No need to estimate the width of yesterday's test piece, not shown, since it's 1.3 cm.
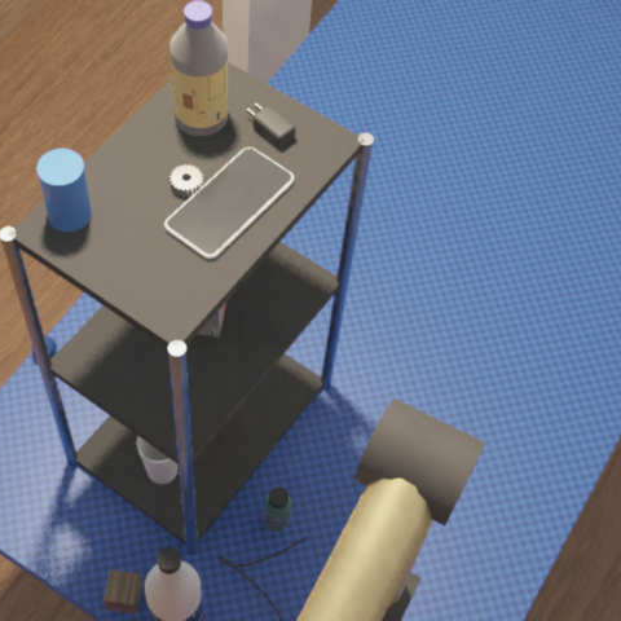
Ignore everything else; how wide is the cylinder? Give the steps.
Depth: about 120.8 cm
Edge pixels: (43, 194), (86, 186)
Size in pixels = sqrt((86 - 43)^2 + (194 - 186)^2) = 44 px
Focal length: about 1100 px
Real size = depth * size in pixels / focal length = 120.8 * 44 / 1100 = 4.8 cm
